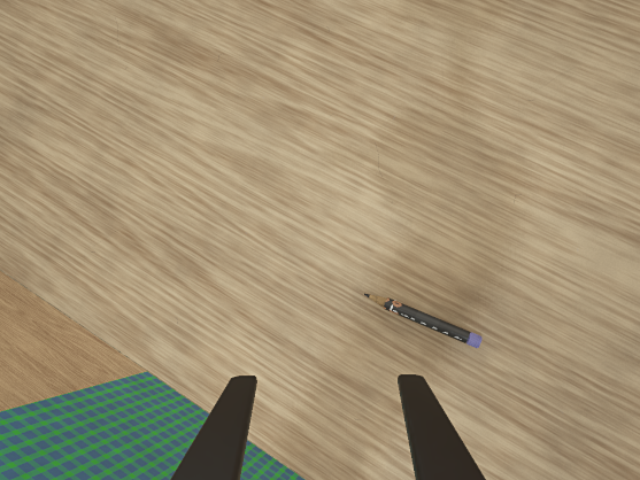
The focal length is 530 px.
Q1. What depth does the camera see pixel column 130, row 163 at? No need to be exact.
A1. Roughly 0.49 m from the viewpoint.

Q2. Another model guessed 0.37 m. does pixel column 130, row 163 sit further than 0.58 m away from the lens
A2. No

